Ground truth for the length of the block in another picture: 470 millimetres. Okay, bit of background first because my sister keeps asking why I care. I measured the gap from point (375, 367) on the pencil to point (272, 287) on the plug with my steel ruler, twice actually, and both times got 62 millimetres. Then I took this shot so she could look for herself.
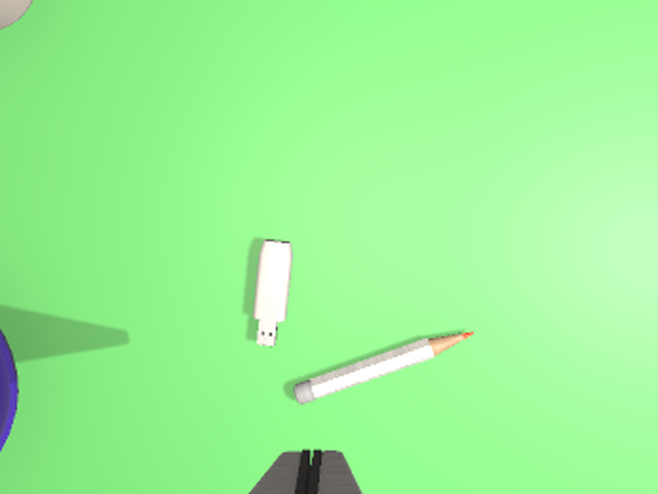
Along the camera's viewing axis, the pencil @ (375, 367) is 274 millimetres out.
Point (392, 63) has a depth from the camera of 269 millimetres.
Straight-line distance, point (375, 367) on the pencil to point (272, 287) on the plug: 62 millimetres.
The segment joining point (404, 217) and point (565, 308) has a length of 89 millimetres.
